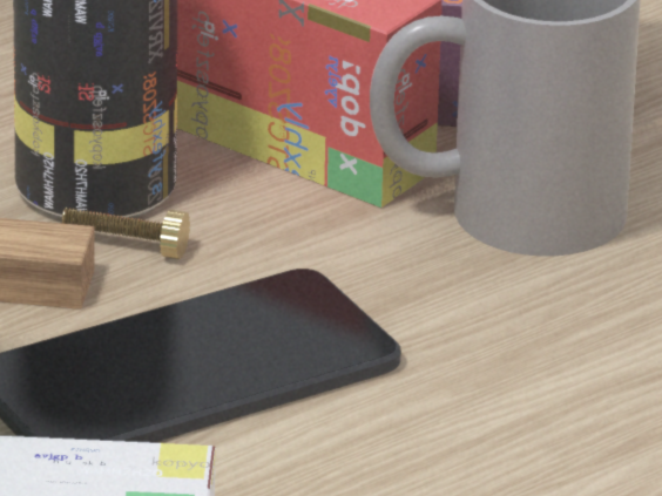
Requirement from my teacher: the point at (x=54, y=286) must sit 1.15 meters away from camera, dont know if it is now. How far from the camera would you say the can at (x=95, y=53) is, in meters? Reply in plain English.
Its depth is about 2.04 meters.
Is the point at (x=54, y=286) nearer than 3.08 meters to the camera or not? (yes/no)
Yes
